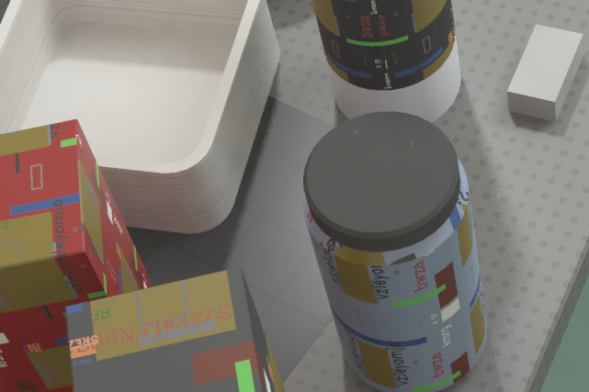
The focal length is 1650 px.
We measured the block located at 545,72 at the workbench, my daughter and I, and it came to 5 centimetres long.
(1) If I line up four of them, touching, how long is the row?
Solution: 20 centimetres.
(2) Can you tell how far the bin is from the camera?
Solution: 89.8 centimetres.
